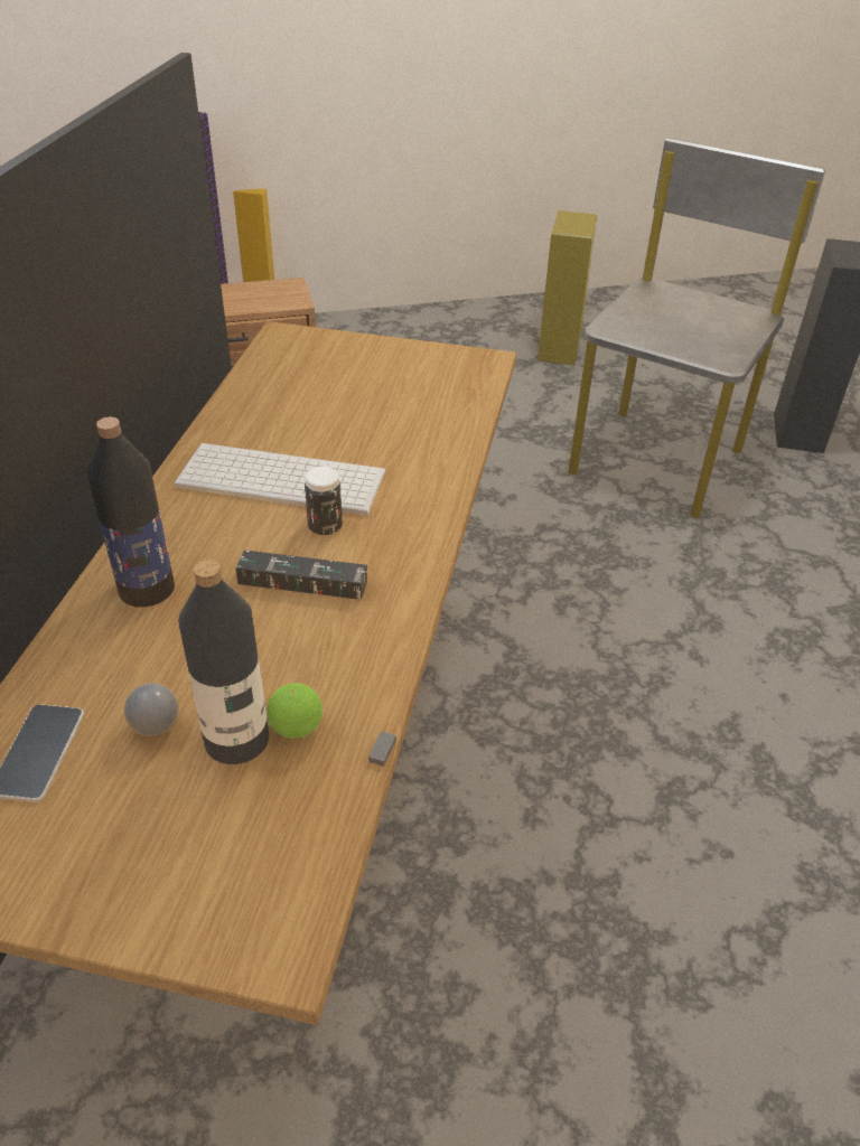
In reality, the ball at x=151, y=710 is 0.068 meters wide.
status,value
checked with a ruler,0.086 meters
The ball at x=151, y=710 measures 0.086 meters across.
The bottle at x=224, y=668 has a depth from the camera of 1.484 meters.
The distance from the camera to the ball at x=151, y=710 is 1.624 meters.
